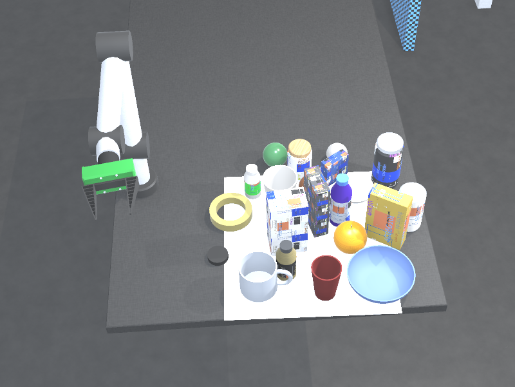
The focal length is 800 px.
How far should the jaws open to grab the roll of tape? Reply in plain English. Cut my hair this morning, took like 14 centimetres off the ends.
Measured across, the roll of tape comes to 11 centimetres.
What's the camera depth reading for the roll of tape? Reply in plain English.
The distance between the lens and the roll of tape is 208 centimetres.
